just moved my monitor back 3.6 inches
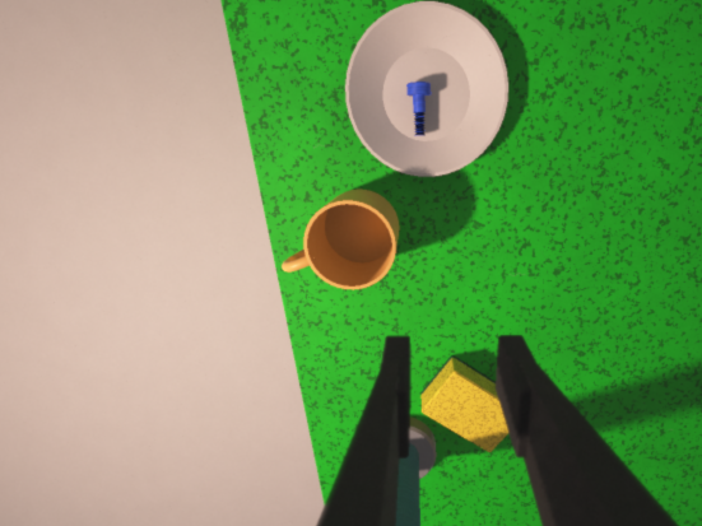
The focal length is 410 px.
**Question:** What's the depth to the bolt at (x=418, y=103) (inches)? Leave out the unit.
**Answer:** 15

